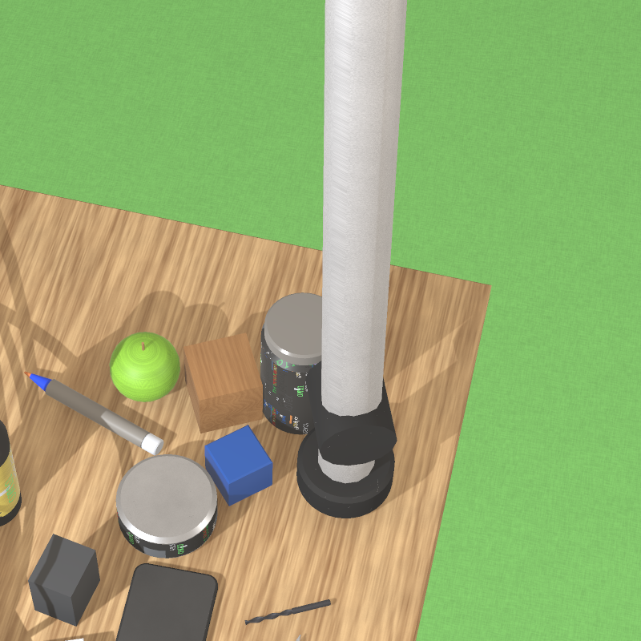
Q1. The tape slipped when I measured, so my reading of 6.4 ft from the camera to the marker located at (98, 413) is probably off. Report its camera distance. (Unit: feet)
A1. about 5.2 ft

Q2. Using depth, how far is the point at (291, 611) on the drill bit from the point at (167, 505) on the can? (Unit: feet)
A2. about 0.4 ft

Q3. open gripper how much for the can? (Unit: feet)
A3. about 0.3 ft

